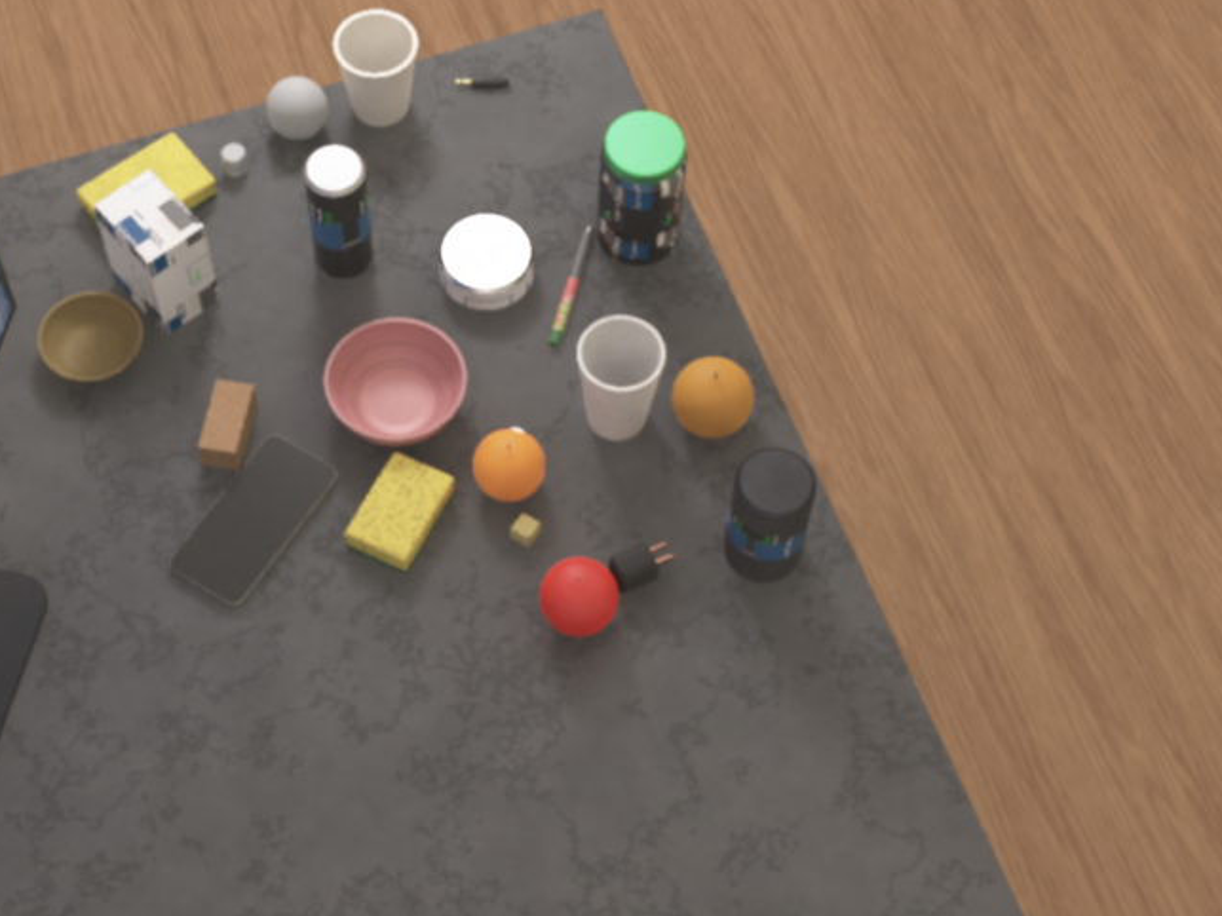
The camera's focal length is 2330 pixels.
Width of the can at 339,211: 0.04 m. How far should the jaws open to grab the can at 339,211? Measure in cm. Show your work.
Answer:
Real span = 4.0 cm (your figure)
So the width is 4.0 cm.
